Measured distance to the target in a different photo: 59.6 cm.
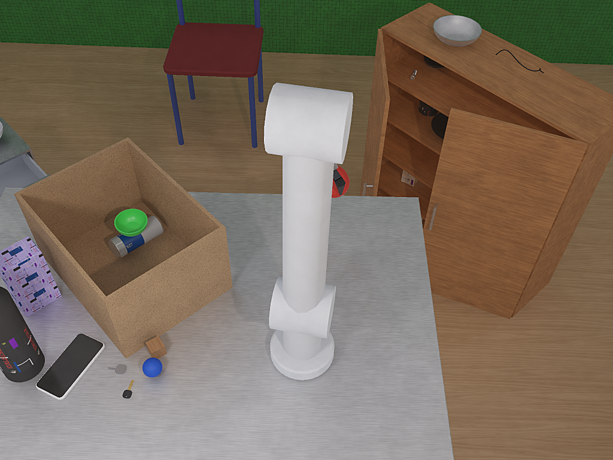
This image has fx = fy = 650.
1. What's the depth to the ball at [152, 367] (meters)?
1.39 meters.
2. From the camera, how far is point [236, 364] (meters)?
1.44 meters.
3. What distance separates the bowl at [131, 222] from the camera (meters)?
1.63 meters.
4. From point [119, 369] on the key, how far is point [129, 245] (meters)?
0.33 meters.
